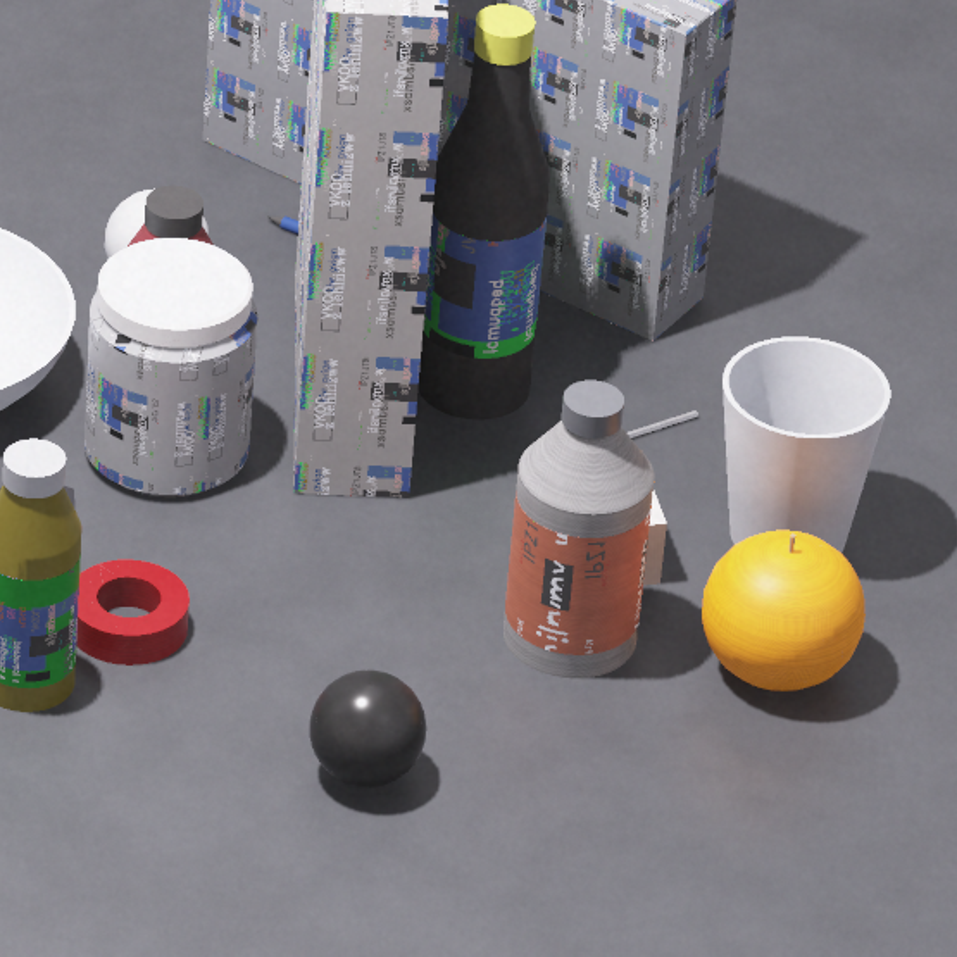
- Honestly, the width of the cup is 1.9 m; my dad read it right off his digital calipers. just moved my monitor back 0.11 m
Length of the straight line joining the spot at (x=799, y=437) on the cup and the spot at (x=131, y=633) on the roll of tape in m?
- My estimate is 0.35 m.
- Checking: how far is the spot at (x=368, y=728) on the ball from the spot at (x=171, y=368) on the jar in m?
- approx 0.25 m
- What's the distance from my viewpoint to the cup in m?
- Roughly 3.26 m from the viewpoint.
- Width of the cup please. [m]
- 1.9 m can't be right. It looks like about 0.07 m.
